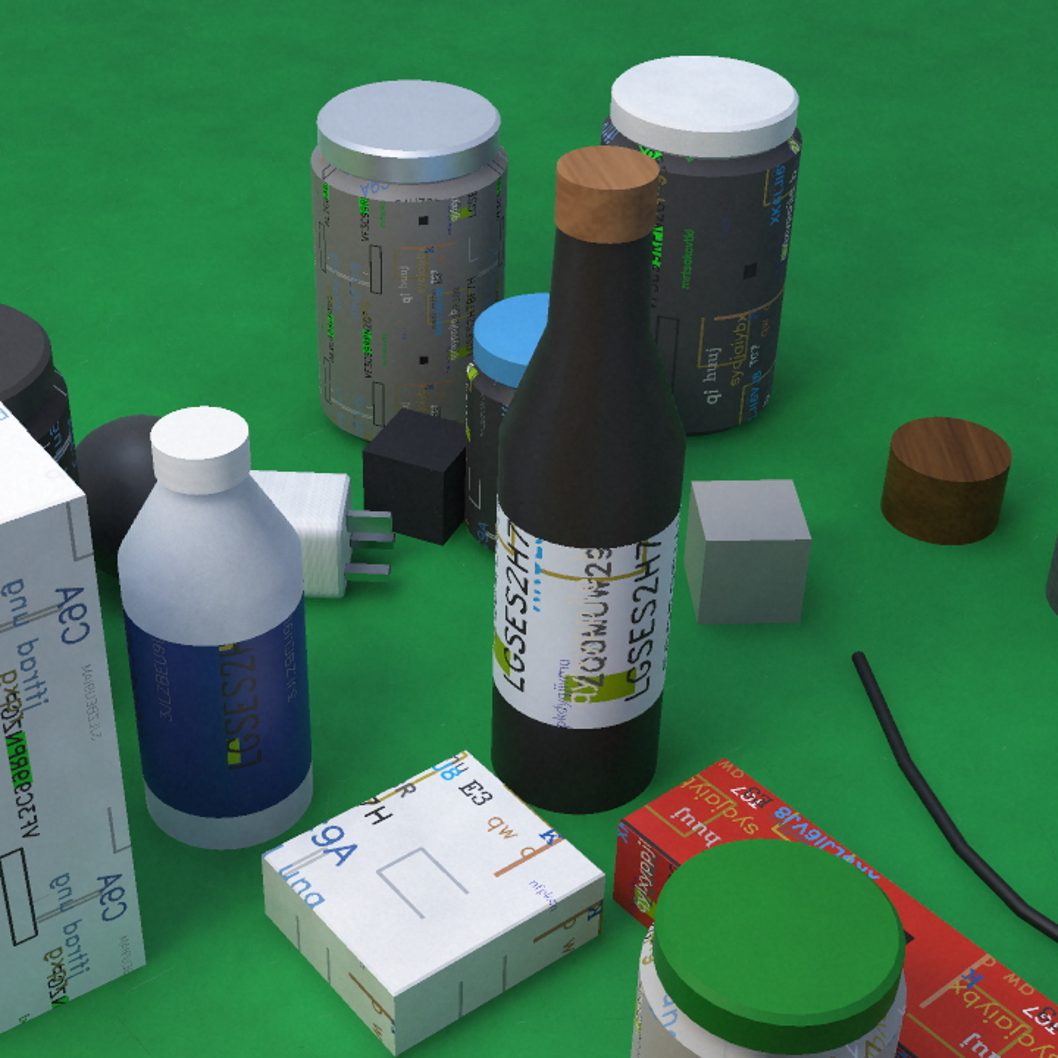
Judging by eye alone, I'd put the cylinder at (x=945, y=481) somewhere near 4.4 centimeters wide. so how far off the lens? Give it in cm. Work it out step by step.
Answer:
True size ≈ 4.8 cm
Edges: (887, 471), (1004, 491)
Apparent size = √((1004 - 887)² + (491 - 471)²) = 119 px
Focal length ≈ 1910 px
Distance = focal length · true size / apparent size = 1910 · 4.8 / 119 = 77.0 cm
